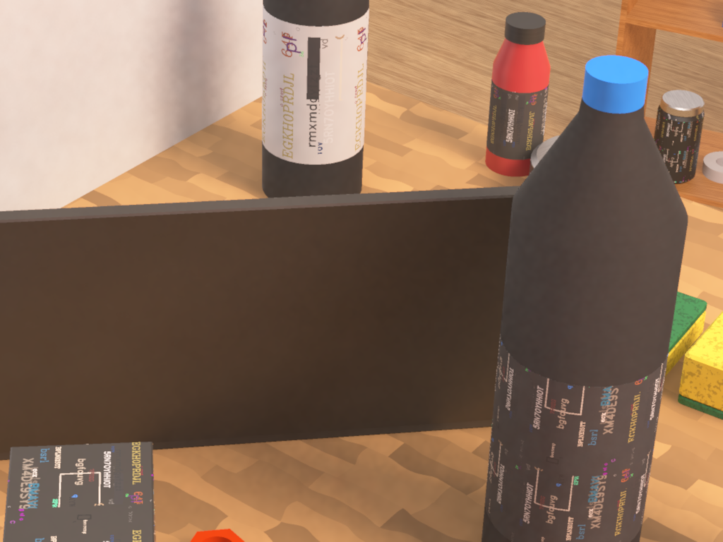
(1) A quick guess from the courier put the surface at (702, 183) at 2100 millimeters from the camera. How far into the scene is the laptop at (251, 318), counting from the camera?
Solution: The laptop at (251, 318) sits about 1036 millimeters away.
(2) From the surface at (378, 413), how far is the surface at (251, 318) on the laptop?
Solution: 130 millimeters or so.
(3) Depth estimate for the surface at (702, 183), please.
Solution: Estimated at 2859 millimeters.
